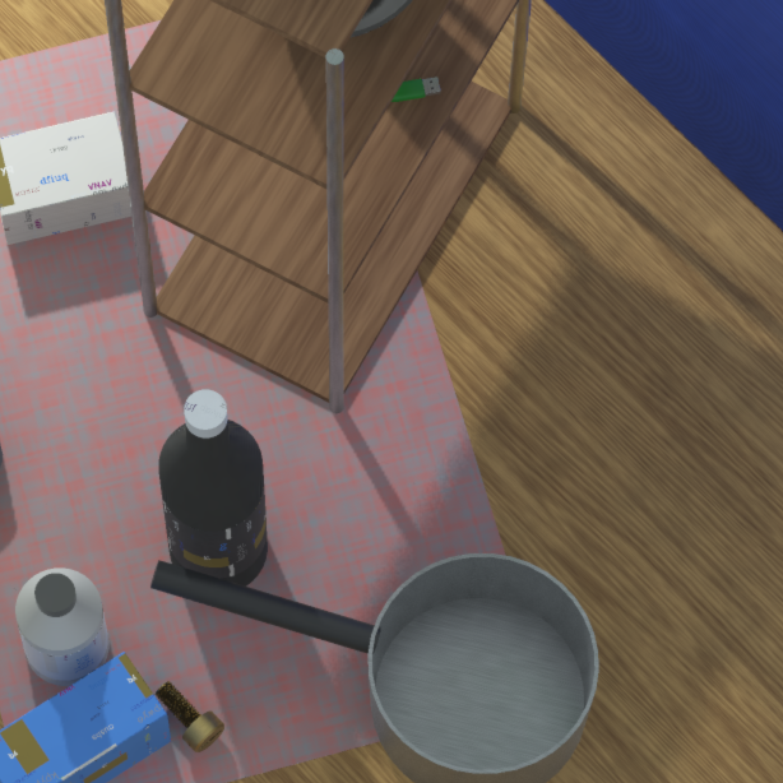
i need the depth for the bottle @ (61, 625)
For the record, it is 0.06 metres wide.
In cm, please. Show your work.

True size ≈ 6.0 cm (as stated)
Opposite edges: (21, 636), (103, 616)
Size in the image = √((103 - 21)² + (636 - 616)²) = 84 px
Focal length ≈ 3930 px
Depth = focal length × true size / size in the image = 3930 × 6.0 / 84 = 280.7 cm
